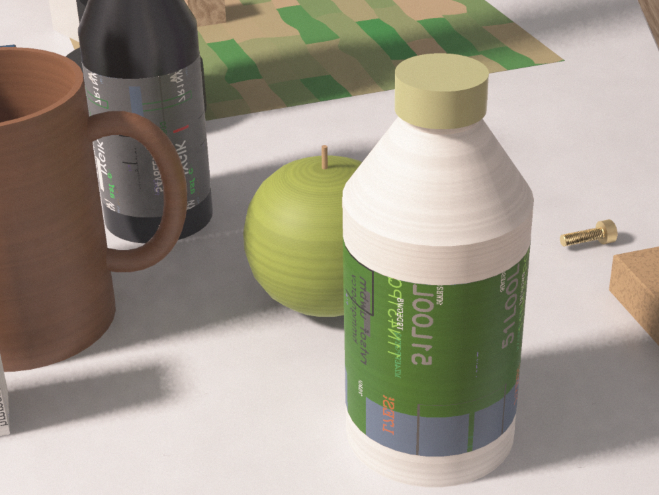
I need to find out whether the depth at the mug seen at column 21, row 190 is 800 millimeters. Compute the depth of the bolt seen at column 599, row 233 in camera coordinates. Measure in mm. 559
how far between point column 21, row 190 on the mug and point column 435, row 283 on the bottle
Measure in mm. 170
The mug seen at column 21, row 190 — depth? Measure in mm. 449
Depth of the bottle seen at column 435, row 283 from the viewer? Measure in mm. 379
